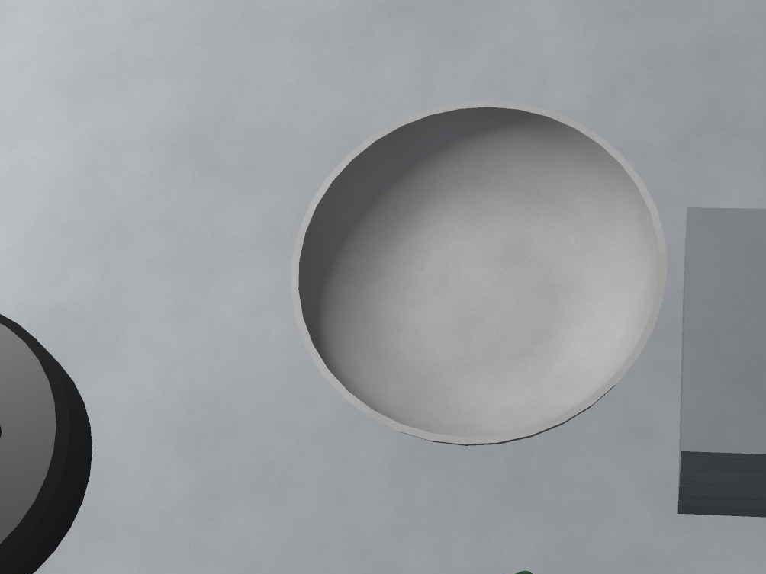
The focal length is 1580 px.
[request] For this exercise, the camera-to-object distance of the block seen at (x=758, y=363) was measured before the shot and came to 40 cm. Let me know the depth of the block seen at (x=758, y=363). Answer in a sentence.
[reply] The depth is 40 cm.
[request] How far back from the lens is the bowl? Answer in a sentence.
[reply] It's 47.7 cm away.
